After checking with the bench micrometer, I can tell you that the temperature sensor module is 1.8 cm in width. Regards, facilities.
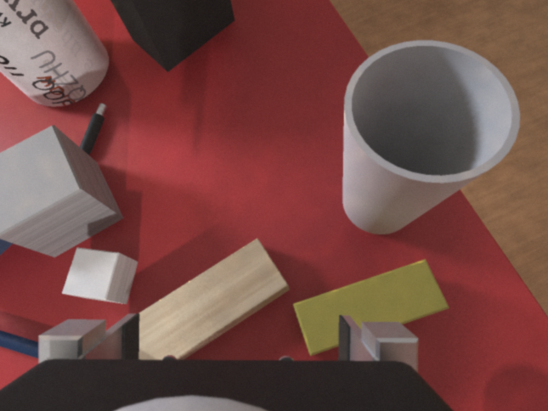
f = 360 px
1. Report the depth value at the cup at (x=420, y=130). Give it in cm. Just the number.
20.3
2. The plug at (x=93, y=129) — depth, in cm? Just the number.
27.4
